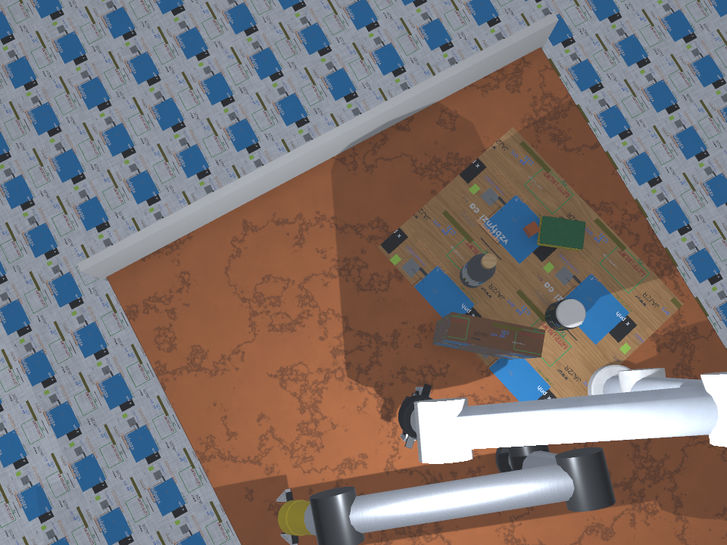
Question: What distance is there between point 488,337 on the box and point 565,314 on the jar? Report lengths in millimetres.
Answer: ~285 mm.

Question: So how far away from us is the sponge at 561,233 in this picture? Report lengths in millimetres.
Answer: ~1662 mm.

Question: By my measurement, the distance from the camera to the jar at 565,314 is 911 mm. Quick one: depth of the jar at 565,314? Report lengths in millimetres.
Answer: 911 mm.

